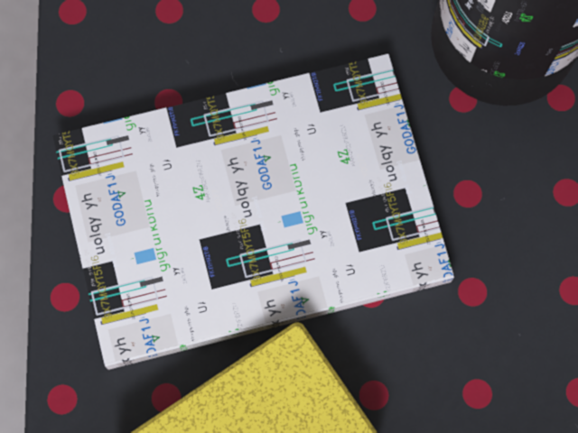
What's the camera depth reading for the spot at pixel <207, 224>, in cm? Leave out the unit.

64.7

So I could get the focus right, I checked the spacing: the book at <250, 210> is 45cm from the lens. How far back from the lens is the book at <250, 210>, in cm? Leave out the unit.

45

